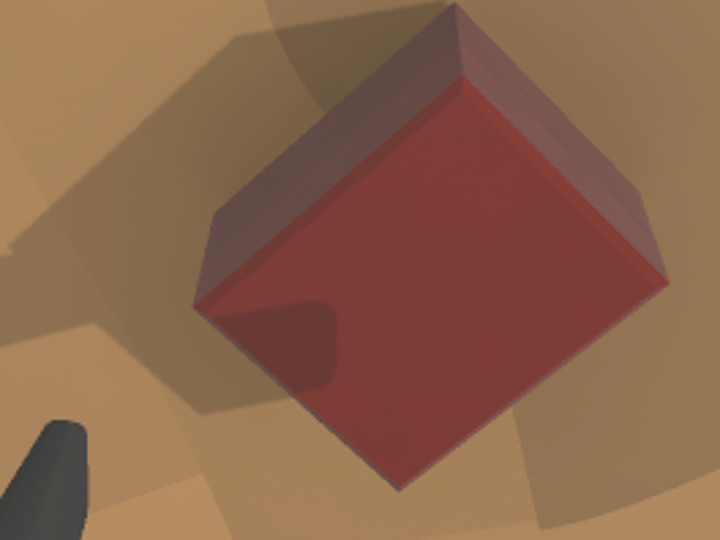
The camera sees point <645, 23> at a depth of 23 centimeters.
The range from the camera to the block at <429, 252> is 21 centimeters.
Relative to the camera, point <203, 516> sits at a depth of 28 centimeters.
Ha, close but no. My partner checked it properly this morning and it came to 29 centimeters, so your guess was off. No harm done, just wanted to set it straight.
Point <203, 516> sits 29 centimeters from the camera.
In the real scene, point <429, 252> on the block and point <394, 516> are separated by 8 centimeters, point to point.
